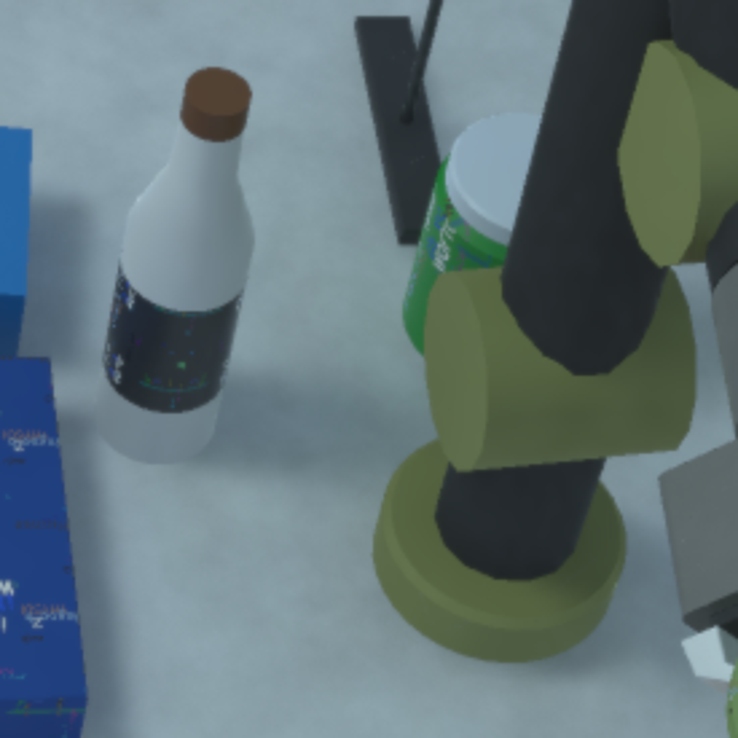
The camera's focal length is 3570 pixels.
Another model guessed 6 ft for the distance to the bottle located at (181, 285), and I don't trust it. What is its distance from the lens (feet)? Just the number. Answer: 5.4
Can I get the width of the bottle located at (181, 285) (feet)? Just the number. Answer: 0.2
